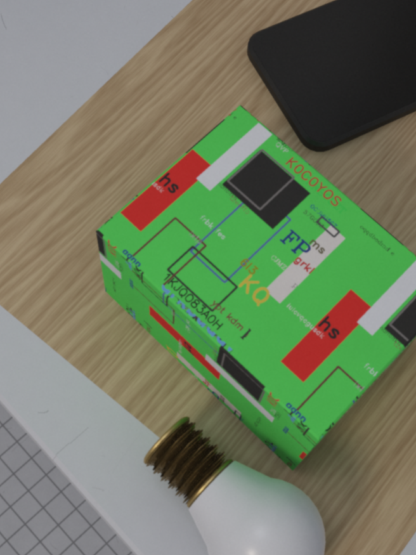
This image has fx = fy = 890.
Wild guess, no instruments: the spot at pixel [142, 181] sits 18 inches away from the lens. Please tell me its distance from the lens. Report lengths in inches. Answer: 16.5 inches.
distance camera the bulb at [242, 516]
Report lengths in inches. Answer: 12.7 inches.
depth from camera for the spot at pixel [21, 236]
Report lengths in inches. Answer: 15.9 inches.
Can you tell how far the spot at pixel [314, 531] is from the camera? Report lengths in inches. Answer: 12.9 inches.
